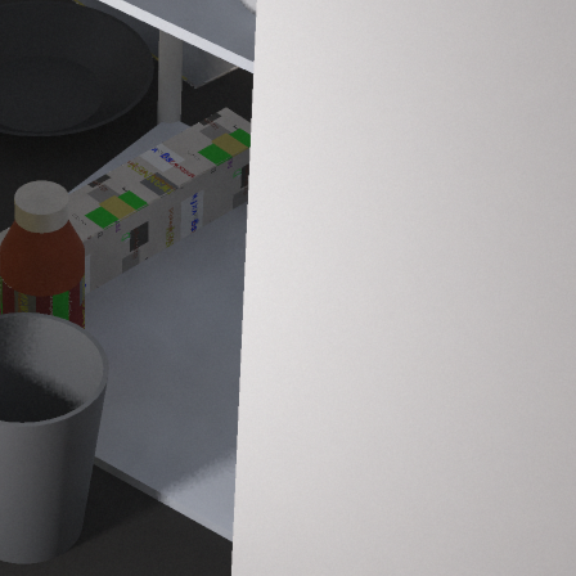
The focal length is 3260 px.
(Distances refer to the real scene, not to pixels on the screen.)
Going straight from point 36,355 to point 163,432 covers 0.4 ft.
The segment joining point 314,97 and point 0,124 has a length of 2.1 ft.
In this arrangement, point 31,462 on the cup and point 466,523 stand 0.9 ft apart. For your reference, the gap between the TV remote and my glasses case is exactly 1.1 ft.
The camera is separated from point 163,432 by 5.8 ft.
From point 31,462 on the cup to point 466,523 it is 0.9 ft.
